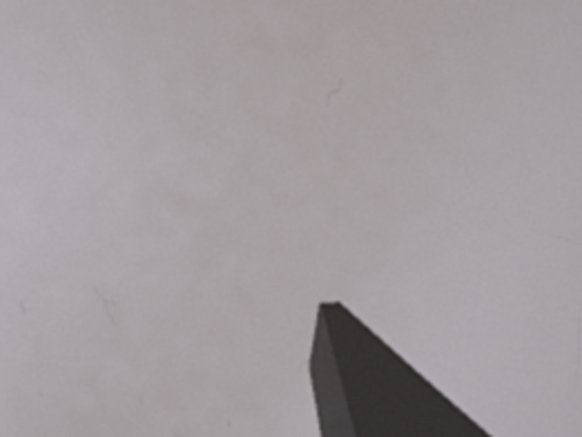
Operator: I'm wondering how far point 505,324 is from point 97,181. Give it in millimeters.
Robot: 172 mm.
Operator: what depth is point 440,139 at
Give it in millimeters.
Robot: 237 mm.
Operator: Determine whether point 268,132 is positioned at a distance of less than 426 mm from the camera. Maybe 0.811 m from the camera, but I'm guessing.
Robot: Yes.
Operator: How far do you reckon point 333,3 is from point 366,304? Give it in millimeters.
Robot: 114 mm.
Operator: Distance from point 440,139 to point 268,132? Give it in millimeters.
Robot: 58 mm.
